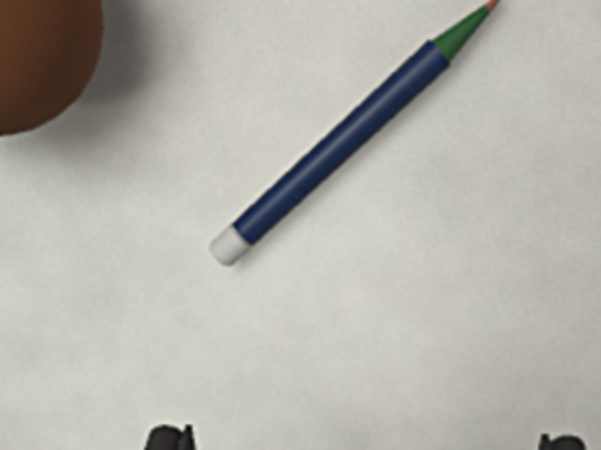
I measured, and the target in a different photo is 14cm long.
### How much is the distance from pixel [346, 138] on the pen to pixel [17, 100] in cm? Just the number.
7.8

